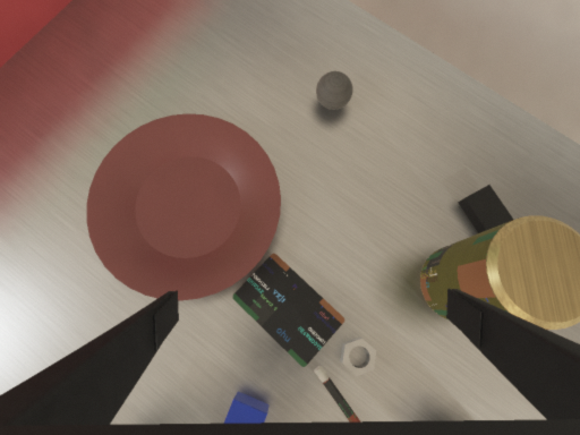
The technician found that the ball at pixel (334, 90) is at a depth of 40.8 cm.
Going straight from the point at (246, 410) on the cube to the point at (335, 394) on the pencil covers 8.7 cm.
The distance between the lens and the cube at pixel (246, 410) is 33.9 cm.
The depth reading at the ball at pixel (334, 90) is 40.8 cm.
